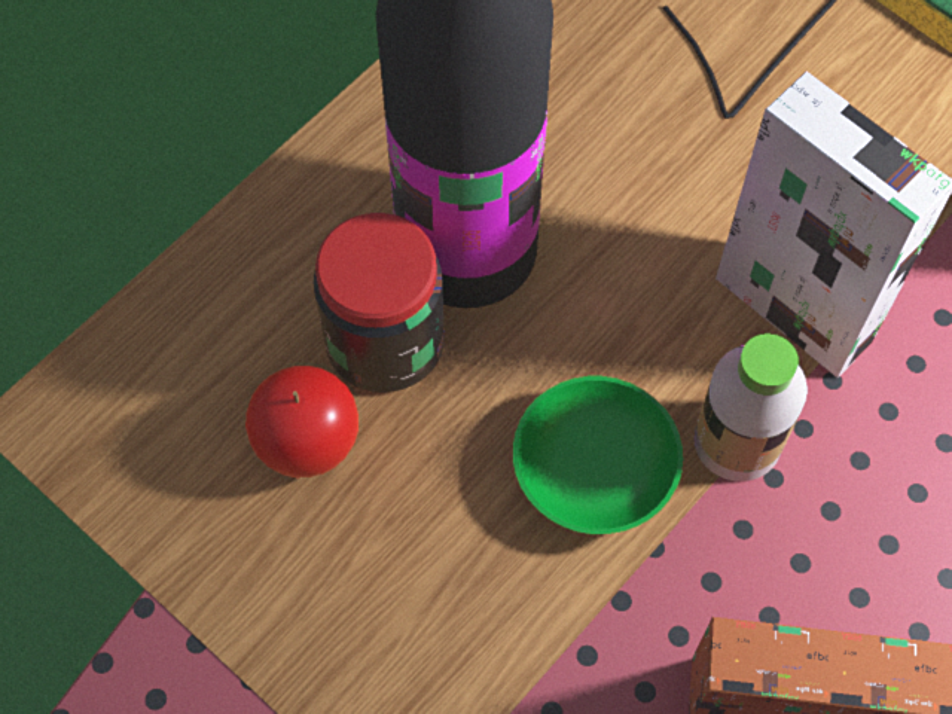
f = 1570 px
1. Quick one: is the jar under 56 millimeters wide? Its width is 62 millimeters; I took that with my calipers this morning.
no
